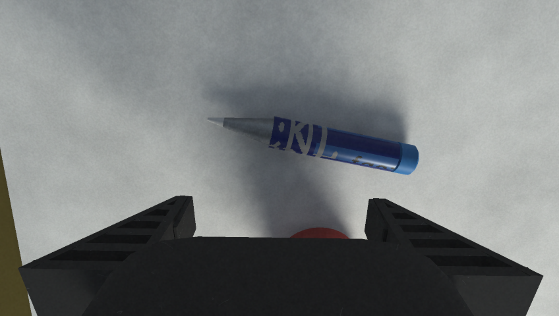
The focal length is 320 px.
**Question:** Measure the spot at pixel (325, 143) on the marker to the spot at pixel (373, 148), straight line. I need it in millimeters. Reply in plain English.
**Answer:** Just about 20 millimeters.

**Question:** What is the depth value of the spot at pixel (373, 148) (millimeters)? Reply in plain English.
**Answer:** Looks like 133 millimeters.

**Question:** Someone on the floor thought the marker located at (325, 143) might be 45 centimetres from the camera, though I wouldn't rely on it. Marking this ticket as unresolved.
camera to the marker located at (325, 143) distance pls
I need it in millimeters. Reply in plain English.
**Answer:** That's 130 millimeters.

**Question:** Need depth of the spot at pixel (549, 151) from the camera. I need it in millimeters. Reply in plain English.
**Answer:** Close to 148 millimeters.

